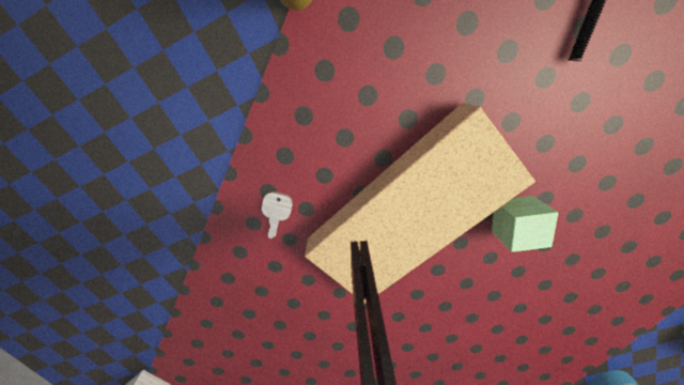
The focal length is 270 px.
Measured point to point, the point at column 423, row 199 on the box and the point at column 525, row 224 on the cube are 3.1 inches apart.
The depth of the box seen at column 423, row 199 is 7.6 inches.
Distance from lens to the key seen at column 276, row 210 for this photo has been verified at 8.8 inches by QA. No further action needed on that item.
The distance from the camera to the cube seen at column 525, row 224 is 7.8 inches.
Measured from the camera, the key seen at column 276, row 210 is 8.8 inches away.
